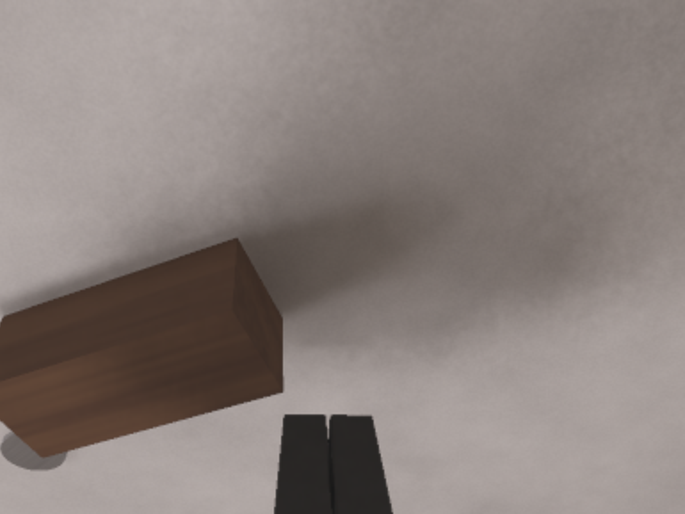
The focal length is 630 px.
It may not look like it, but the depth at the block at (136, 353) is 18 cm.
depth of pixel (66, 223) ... 19 cm
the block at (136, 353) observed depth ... 18 cm
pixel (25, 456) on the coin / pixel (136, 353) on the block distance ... 12 cm
